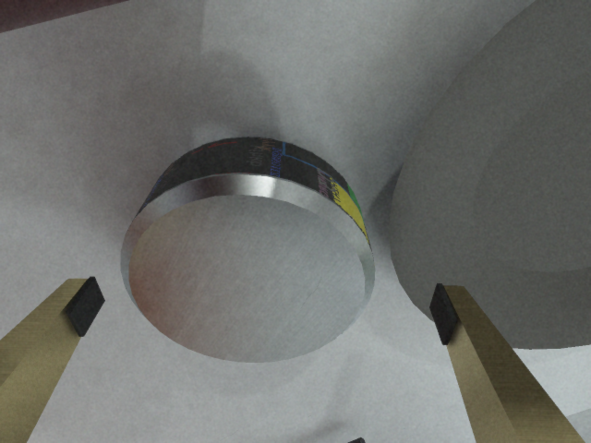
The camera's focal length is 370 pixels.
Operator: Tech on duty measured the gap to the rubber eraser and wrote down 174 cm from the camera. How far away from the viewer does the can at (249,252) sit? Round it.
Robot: 11 cm.
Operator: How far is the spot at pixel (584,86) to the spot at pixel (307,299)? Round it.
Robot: 11 cm.
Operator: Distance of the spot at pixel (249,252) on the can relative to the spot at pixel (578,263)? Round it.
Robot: 14 cm.
